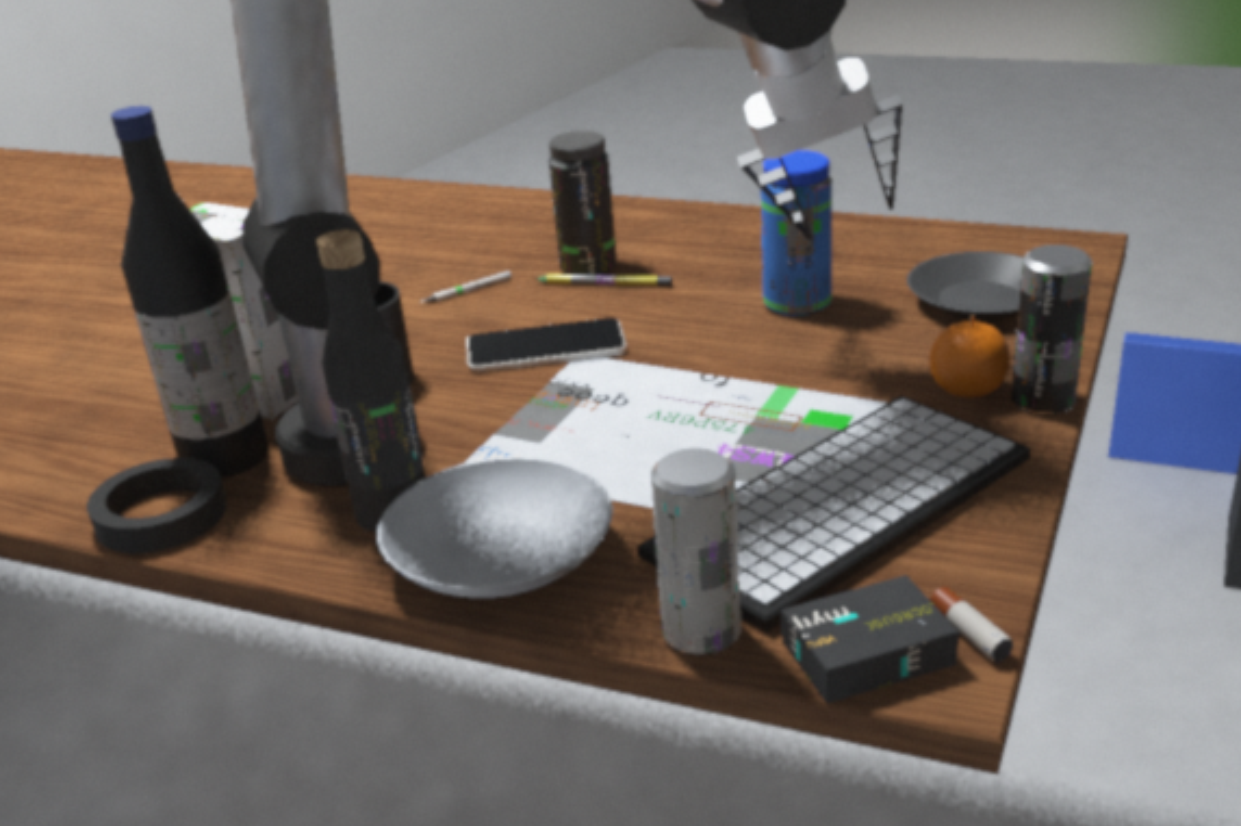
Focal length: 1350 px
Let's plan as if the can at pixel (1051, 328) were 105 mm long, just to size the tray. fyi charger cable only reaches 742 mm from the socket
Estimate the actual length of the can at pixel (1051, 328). ~141 mm
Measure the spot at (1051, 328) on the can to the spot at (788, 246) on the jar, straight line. ~290 mm
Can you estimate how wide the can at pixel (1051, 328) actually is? ~51 mm
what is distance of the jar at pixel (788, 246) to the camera ~1279 mm
